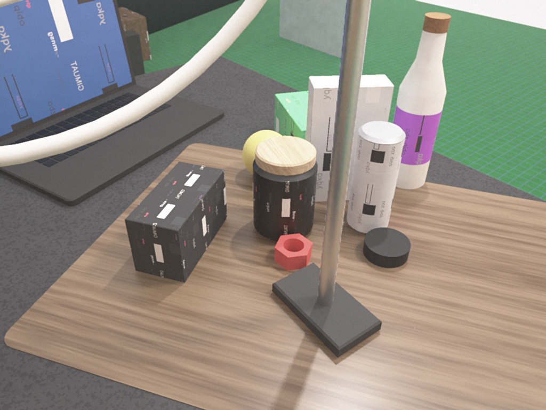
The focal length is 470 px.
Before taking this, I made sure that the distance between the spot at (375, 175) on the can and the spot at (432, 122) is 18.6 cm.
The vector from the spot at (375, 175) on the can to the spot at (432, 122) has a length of 18.6 cm.
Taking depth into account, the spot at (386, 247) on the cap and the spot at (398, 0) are 685 cm apart.
